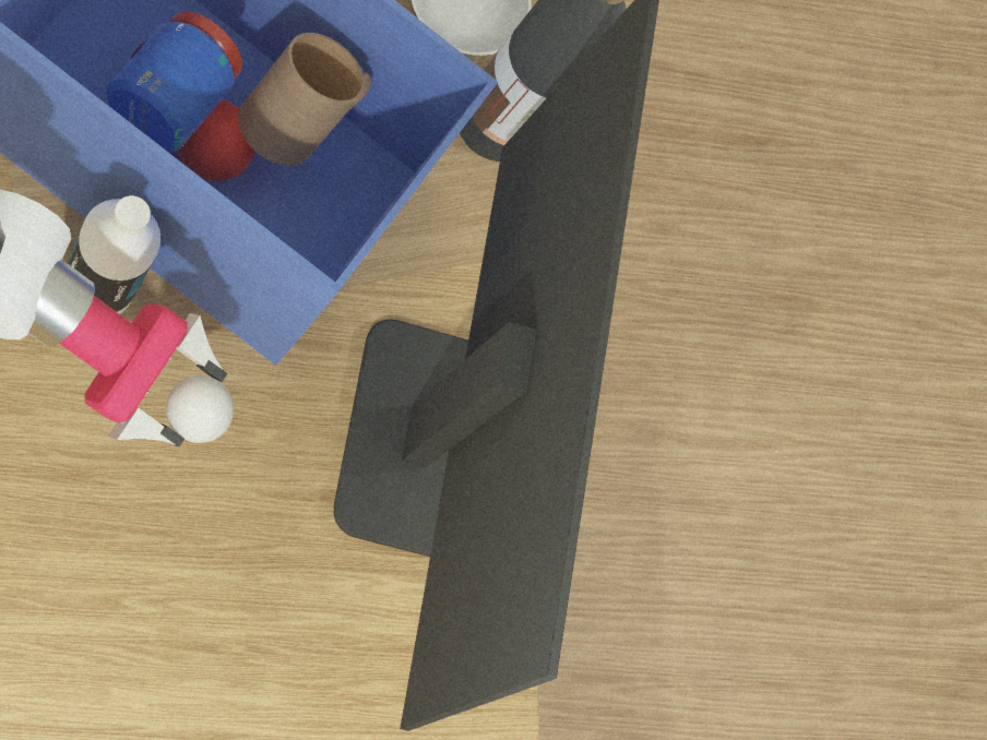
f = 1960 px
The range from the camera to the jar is 1.74 m.
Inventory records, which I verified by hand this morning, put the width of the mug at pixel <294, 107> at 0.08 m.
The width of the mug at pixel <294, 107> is 0.08 m.
